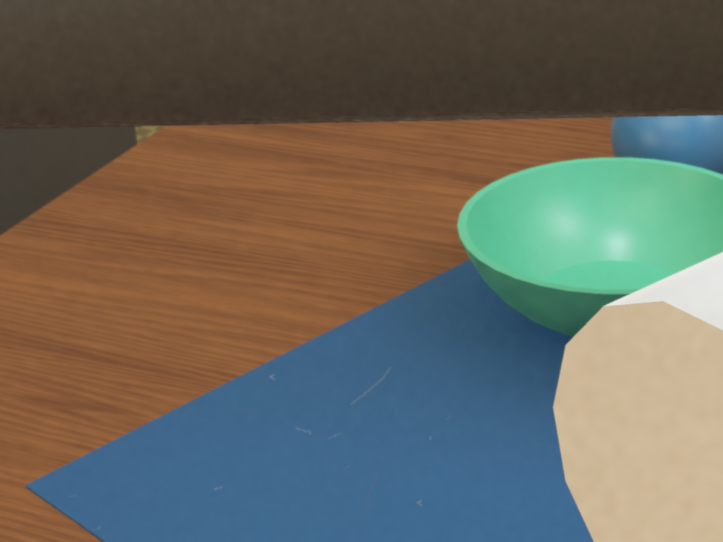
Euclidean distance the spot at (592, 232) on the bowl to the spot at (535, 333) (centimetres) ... 6
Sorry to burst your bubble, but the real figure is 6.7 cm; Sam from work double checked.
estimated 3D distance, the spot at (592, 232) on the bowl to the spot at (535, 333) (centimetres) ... 6.7
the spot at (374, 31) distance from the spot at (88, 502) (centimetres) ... 30.9
